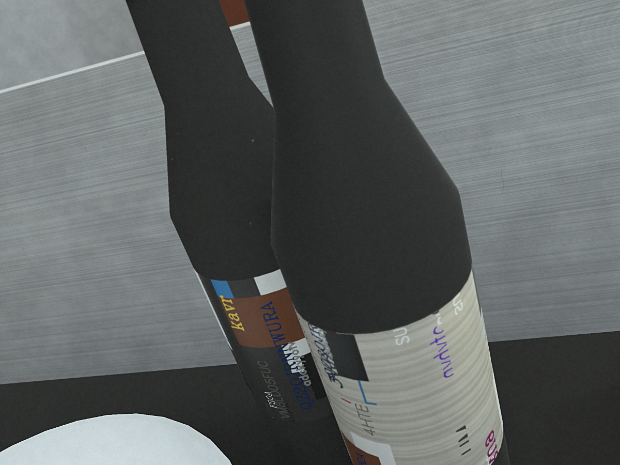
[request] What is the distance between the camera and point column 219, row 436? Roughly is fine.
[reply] 32 centimetres
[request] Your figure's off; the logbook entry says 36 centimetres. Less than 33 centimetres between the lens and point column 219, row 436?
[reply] Nope
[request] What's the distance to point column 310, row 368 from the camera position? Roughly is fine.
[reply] 27 centimetres
